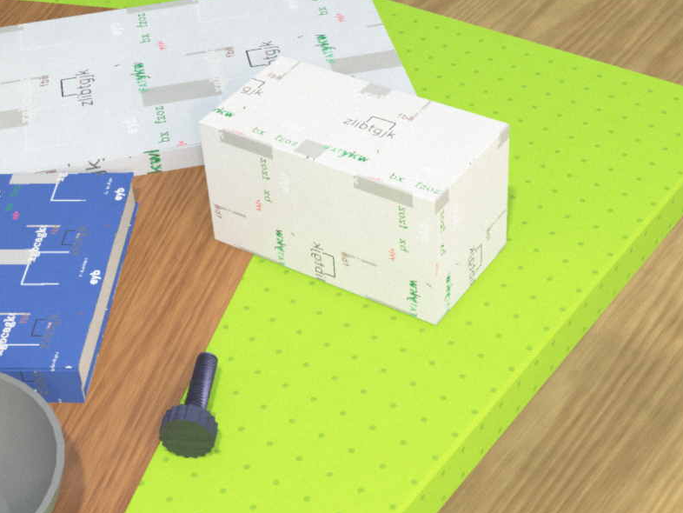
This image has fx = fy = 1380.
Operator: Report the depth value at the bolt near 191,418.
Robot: 57.2cm or so.
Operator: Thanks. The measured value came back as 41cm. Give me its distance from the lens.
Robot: That's given as 41cm.
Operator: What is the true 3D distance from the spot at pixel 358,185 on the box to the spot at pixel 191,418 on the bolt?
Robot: Straight line: 9.2cm.
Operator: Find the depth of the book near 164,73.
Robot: The depth is 57.4cm.
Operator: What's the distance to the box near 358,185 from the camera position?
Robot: That's 44.2cm.
